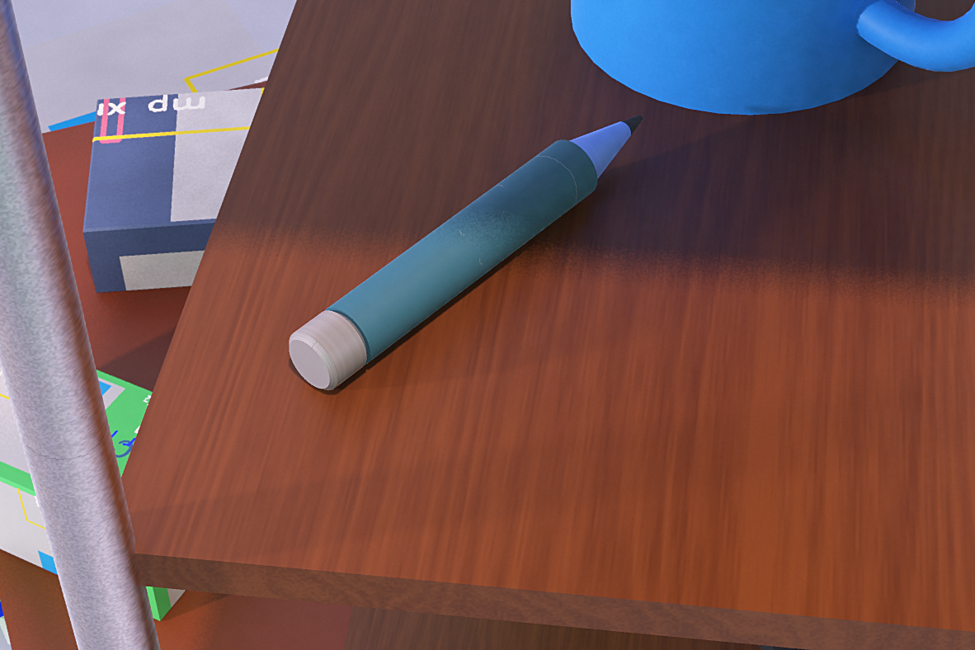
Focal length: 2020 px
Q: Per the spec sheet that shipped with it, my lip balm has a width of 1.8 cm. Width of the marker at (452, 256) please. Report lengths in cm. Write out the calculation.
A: Depth ≈ 37.7 cm
Edge pixels: (450, 218), (489, 270)
Size in pixels = sqrt((489 - 450)^2 + (270 - 218)^2) = 65 px
True size = depth * size in pixels / focal length = 37.7 * 65 / 2020 = 1.2 cm
